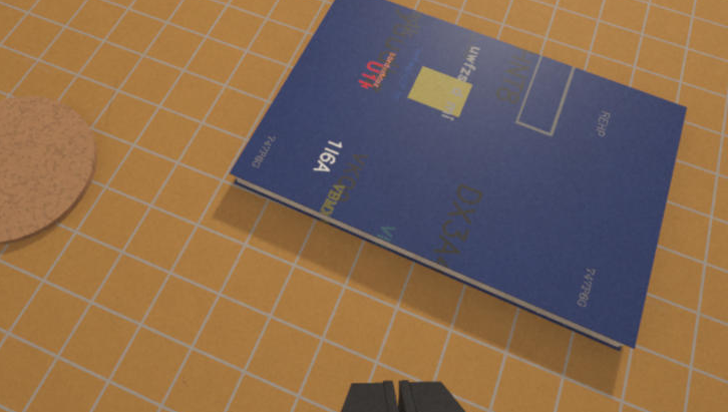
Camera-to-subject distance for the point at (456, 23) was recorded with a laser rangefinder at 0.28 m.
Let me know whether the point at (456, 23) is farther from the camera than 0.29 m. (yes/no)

No.

